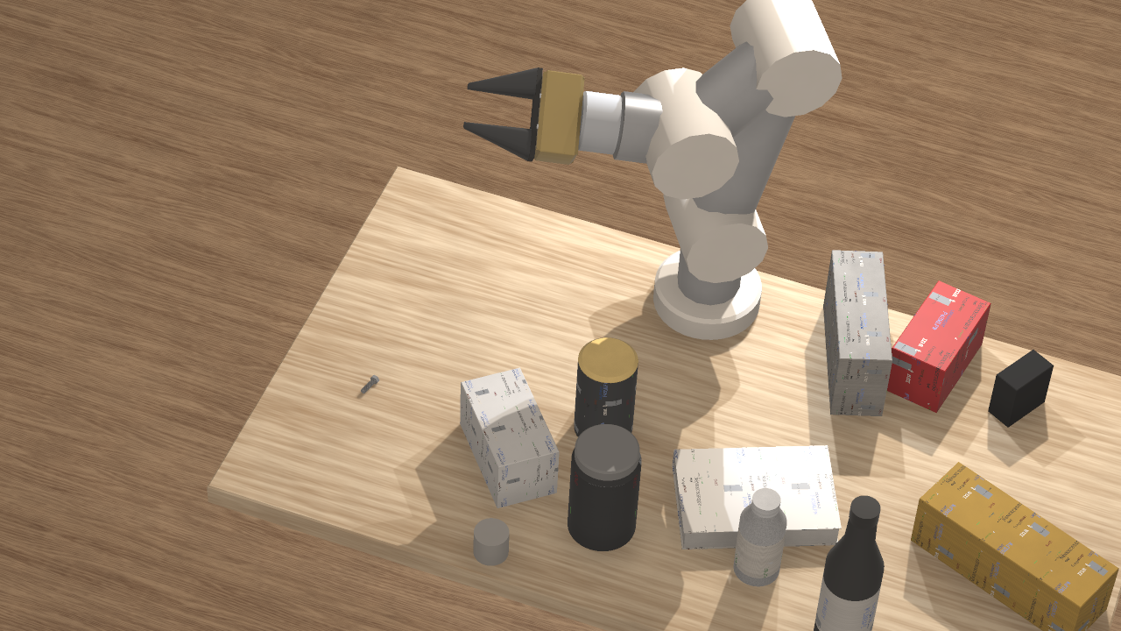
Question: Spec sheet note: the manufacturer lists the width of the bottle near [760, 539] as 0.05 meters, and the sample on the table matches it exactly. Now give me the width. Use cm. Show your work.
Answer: Real size = 5.0 cm (from the question)
There's nothing to calculate: the width is 5.0 cm.
